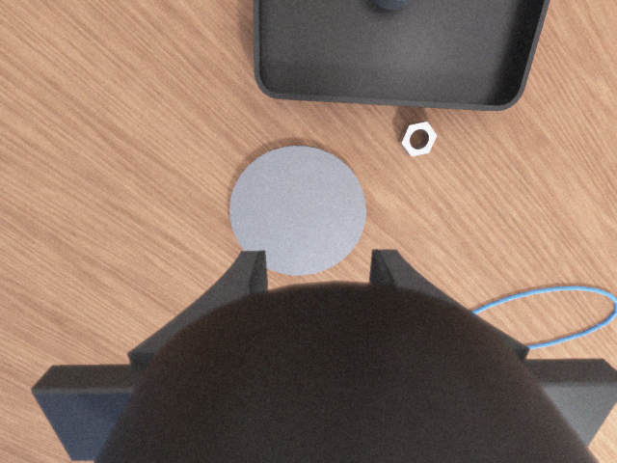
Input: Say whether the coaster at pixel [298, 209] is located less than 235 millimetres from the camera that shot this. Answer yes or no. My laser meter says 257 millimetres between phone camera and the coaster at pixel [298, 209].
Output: No
